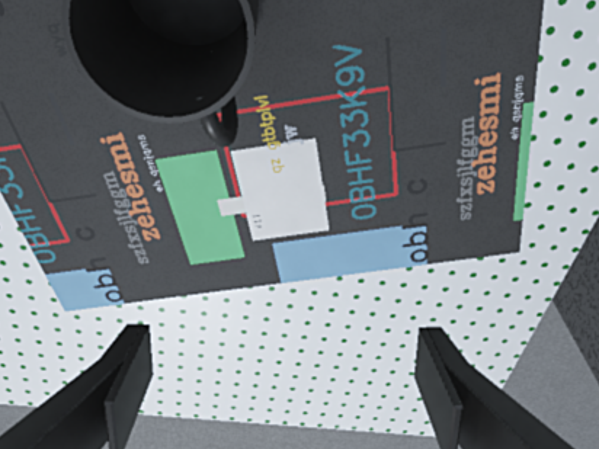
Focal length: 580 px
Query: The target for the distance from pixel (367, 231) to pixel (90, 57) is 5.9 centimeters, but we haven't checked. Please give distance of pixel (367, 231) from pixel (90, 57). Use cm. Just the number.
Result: 25.3
